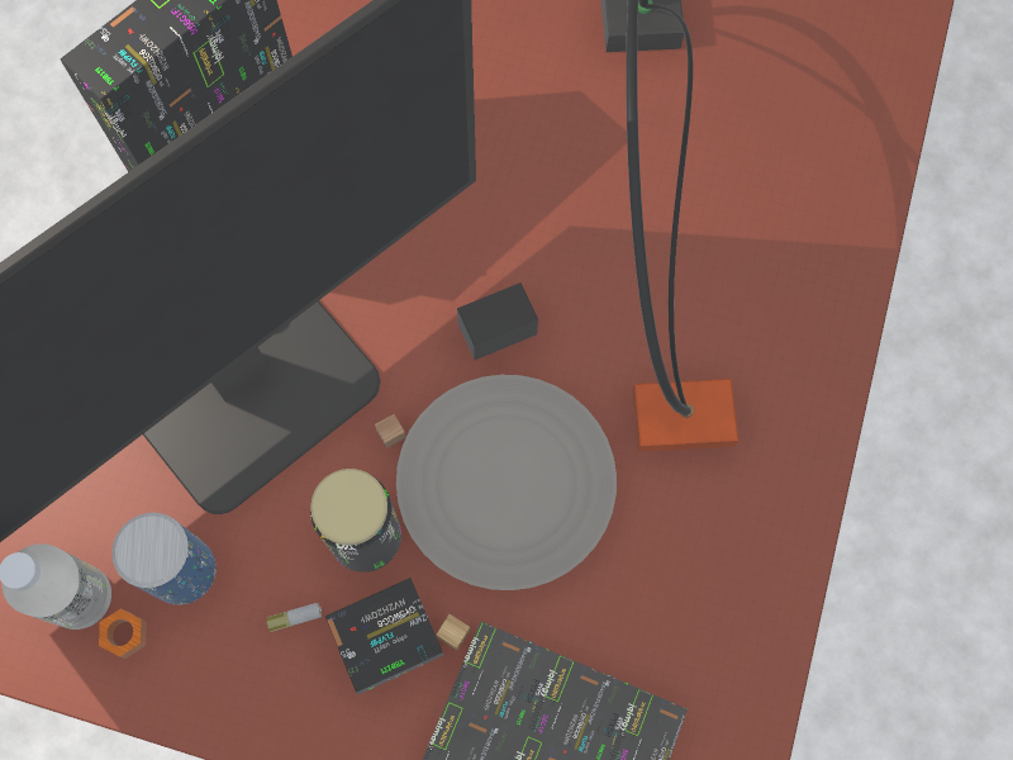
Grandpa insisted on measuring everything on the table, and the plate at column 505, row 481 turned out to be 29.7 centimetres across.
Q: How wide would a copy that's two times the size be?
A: 59.4 centimetres.
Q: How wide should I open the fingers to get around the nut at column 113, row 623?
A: 6.6 centimetres.
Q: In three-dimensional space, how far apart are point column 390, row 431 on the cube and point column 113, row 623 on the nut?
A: 44 centimetres.
